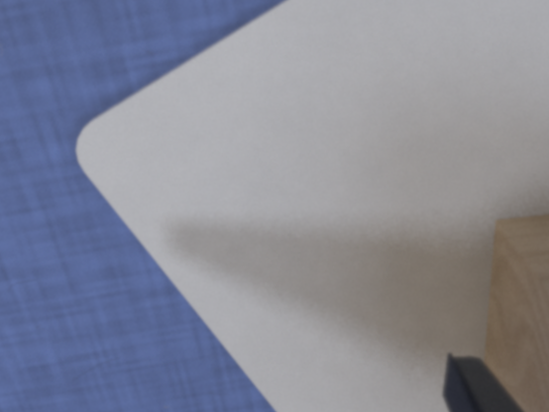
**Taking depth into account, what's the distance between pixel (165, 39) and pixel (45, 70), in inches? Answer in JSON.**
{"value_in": 1.1}

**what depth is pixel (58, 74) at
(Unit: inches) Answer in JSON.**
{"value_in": 6.2}

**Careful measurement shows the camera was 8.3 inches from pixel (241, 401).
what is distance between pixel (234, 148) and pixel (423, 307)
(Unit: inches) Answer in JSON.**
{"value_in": 2.9}

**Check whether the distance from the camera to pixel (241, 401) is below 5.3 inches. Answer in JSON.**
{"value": false}

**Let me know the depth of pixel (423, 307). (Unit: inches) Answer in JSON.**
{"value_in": 7.7}

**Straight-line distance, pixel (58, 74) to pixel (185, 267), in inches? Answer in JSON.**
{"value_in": 2.4}

